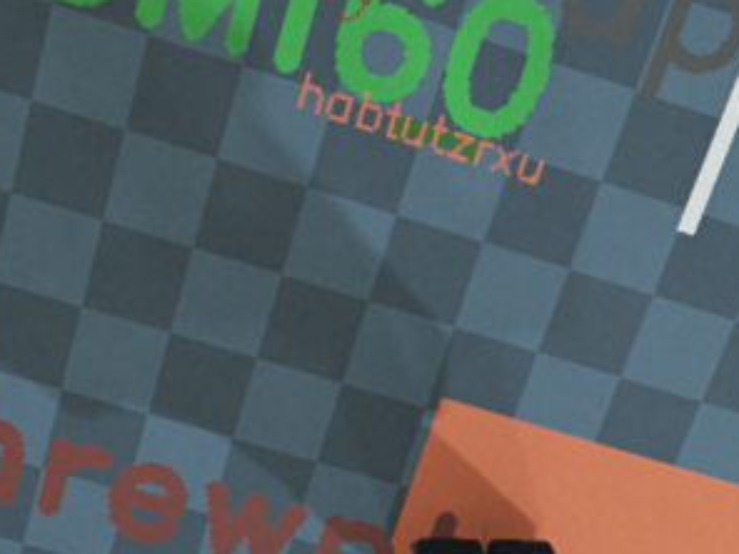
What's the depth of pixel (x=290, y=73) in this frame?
14cm
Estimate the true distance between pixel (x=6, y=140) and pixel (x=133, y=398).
3.9cm
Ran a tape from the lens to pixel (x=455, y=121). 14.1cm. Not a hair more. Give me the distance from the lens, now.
14.1cm
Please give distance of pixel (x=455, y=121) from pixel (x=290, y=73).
2.3cm
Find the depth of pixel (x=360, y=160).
14.2cm
